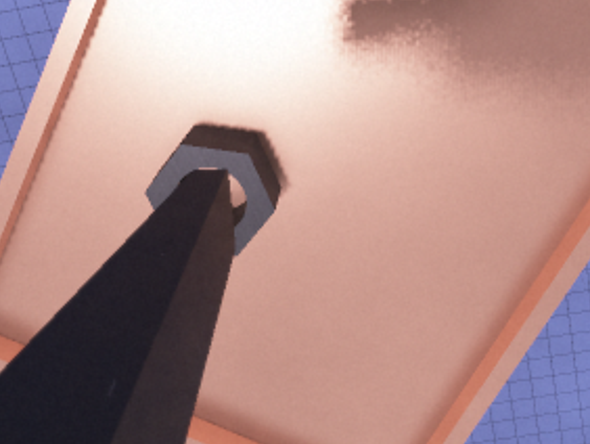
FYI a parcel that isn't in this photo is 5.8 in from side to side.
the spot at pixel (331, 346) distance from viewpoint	12.9 in
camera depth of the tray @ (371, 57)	10.9 in
